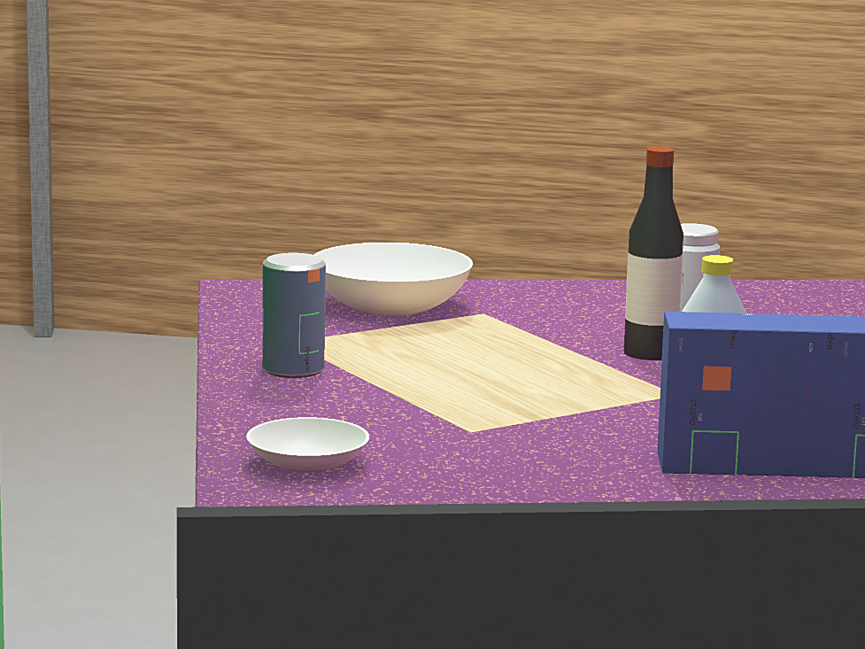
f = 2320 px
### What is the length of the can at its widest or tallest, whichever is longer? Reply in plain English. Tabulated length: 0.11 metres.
0.11 metres end to end.

